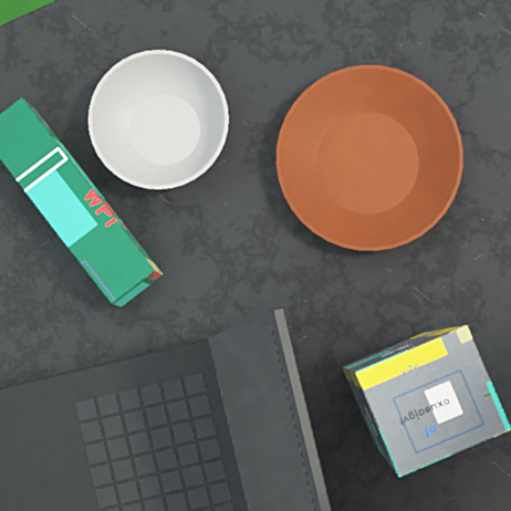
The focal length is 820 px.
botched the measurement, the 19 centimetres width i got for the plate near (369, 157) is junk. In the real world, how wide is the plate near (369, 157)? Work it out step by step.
Distance ~ 69.2 cm
Endpoints: (277, 158), (462, 158)
Apparent size = 462 - 277 = 185 px
Actual size = distance * apparent size / focal length = 69.2 * 185 / 820 = 15.6 cm
